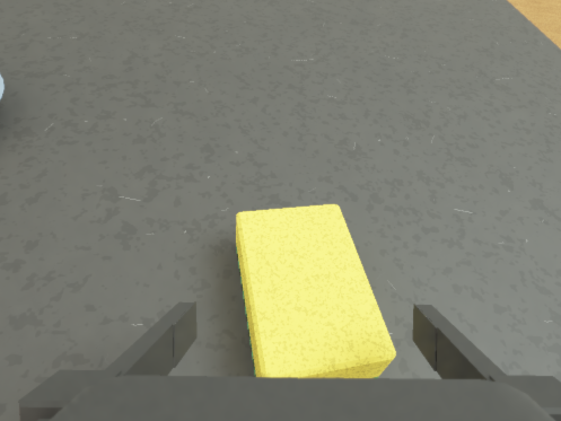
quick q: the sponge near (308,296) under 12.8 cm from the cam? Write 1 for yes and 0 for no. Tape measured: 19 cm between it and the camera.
0

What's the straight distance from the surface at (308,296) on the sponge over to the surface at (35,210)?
About 18.7 cm

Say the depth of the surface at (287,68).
About 40.9 cm

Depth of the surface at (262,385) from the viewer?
About 7.4 cm

